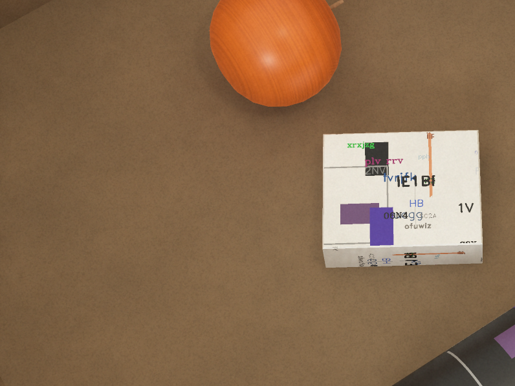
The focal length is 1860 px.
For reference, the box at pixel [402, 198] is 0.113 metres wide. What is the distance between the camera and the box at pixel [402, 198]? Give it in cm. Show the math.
Real size ≈ 11.3 cm (as stated)
Edges: (323, 201), (480, 196)
Size in the image = sqrt((480 - 323)^2 + (201 - 196)^2) = 157 px
Depth = focal length * real size / size in the image = 1860 * 11.3 / 157 = 133.9 cm
